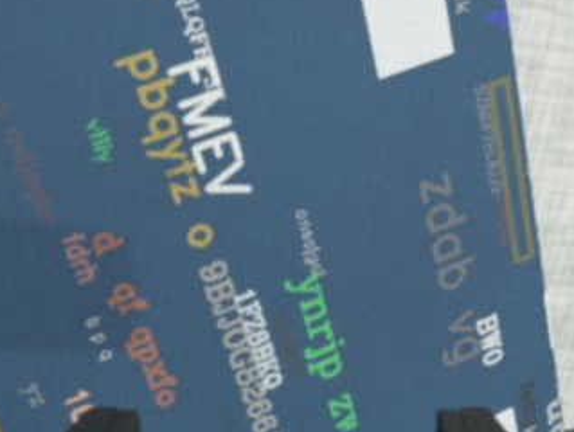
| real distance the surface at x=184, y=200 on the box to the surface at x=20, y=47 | 3 cm |
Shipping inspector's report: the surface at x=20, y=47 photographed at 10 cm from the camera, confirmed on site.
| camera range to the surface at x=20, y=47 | 10 cm |
